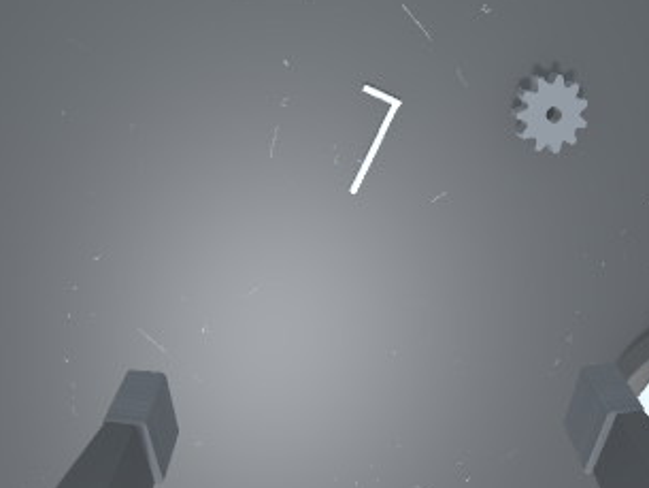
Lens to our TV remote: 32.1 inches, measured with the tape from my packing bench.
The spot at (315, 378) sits 11.5 inches from the camera.
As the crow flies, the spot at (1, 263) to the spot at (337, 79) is 8.1 inches.
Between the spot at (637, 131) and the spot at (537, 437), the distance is 8.2 inches.
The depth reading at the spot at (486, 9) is 8.3 inches.
